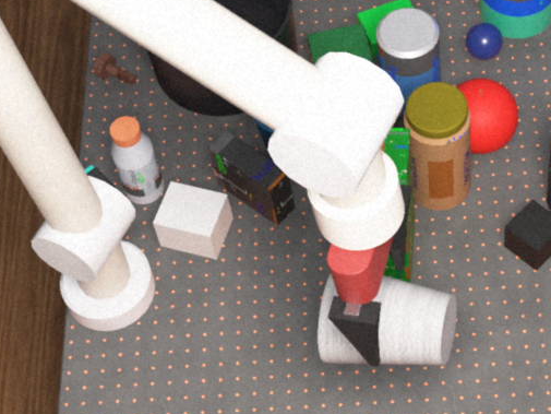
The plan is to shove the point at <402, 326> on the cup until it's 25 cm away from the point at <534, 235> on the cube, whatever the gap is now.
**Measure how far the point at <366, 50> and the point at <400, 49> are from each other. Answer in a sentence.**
The distance is about 11.1 cm.

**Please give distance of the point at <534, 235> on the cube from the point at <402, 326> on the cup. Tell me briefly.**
roughly 29.9 cm

